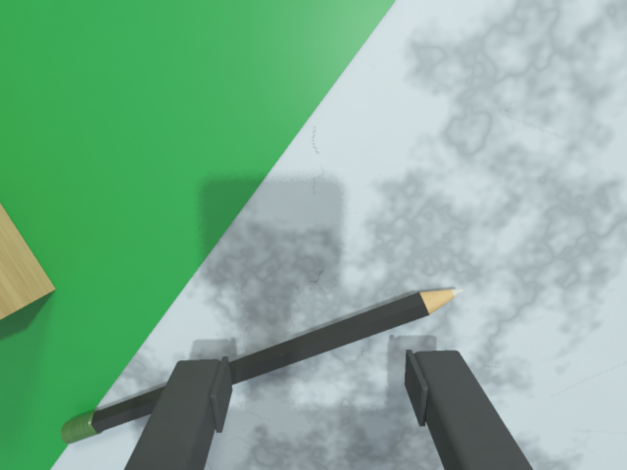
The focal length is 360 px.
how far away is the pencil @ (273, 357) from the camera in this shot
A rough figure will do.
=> About 11 cm.
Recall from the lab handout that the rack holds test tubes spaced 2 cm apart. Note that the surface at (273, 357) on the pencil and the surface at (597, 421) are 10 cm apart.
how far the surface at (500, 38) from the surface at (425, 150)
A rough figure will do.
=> About 3 cm.
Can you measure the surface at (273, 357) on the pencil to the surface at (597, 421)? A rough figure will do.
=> 10 cm.
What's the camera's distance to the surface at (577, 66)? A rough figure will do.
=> About 9 cm.
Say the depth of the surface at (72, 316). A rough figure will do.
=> About 12 cm.
